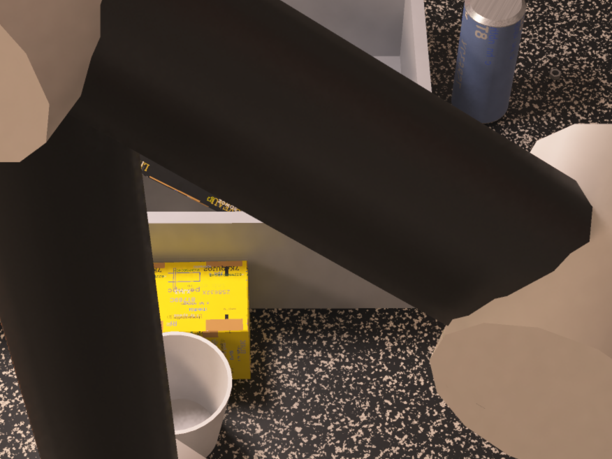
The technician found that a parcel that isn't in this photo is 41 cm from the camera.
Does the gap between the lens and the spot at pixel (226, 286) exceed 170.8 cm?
no

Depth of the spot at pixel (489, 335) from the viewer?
The camera is 56.3 cm from the spot at pixel (489, 335).

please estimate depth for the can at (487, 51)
Approximately 123.9 cm.

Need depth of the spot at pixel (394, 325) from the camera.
Approximately 118.7 cm.

